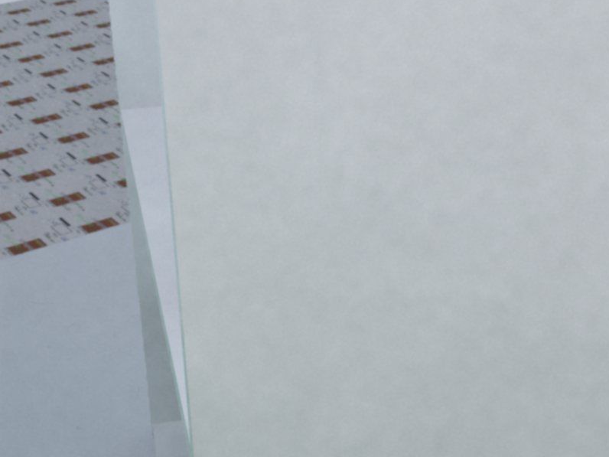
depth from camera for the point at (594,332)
54.6 cm
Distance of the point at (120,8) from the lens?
91.3 cm
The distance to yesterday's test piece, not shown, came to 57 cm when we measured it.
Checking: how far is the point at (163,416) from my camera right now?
107.4 cm
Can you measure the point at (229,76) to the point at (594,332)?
20.6 cm
